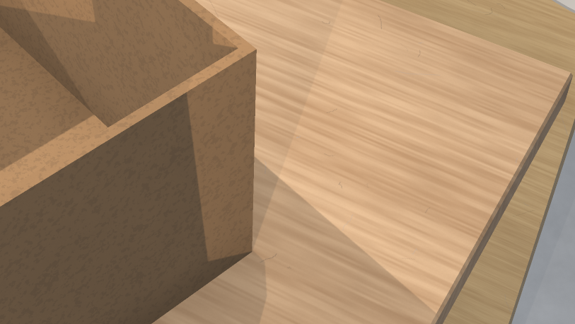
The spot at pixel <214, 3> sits 34 inches from the camera.
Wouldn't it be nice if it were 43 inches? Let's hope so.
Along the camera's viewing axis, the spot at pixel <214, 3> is 34 inches out.
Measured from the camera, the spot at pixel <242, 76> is 23 inches away.
